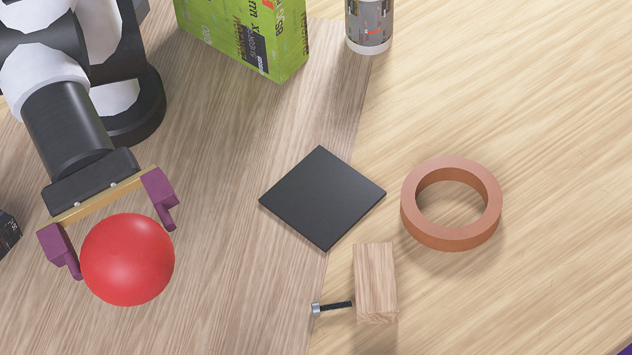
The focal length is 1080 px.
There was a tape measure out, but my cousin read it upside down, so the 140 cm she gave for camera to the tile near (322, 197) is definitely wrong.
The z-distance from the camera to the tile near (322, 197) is 115 cm.
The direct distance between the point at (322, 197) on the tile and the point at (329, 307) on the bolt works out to 14 cm.
